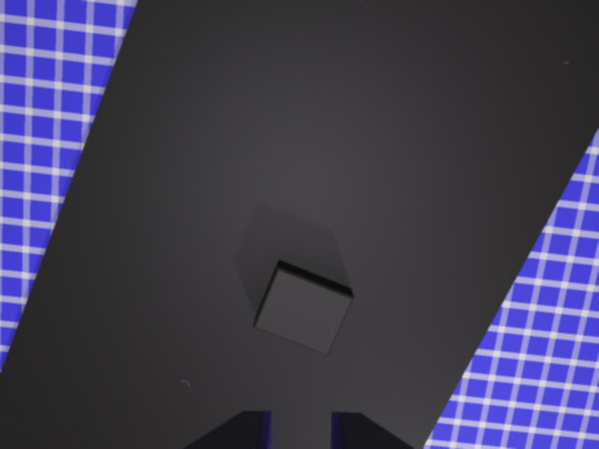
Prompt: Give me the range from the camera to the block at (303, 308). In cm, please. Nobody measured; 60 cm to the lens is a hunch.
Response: 21.1

